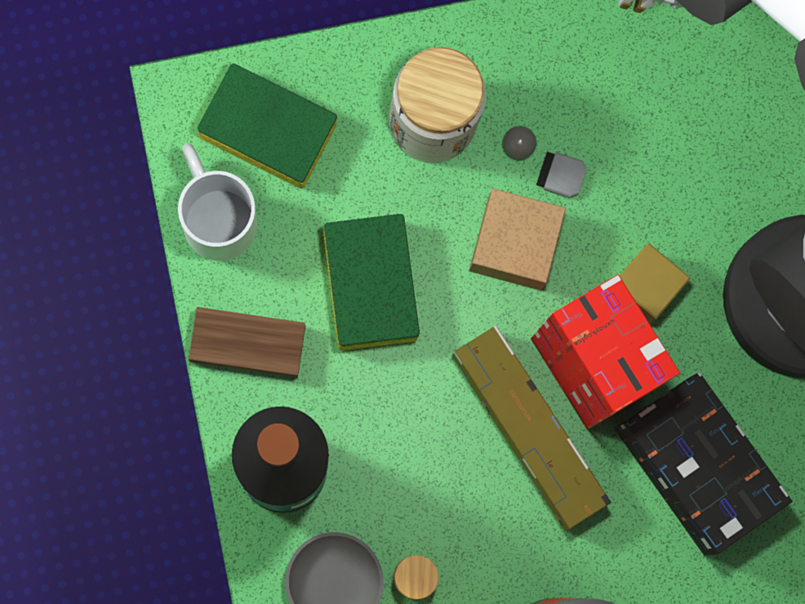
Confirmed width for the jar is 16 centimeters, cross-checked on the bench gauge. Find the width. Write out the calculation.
True span ≈ 16.0 cm (given)
No estimate is needed, so the answer is 16.0 cm.
